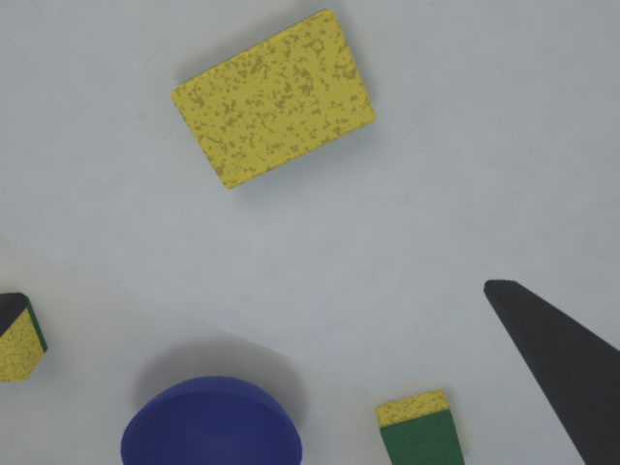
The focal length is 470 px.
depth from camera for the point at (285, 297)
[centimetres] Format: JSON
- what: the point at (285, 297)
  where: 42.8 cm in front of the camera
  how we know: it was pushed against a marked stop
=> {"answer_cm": 42.8}
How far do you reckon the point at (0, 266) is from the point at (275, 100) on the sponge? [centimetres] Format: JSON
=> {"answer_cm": 28}
